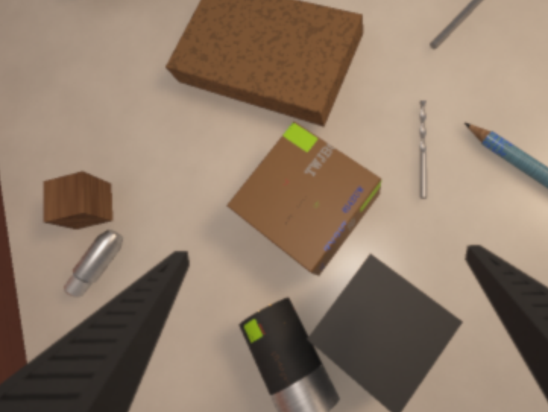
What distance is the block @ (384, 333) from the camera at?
Approx. 17.1 centimeters.

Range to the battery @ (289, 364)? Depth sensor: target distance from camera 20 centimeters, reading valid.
20 centimeters.

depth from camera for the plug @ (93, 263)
Approx. 26.3 centimeters.

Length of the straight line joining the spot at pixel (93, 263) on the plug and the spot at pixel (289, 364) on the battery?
Approx. 15 centimeters.

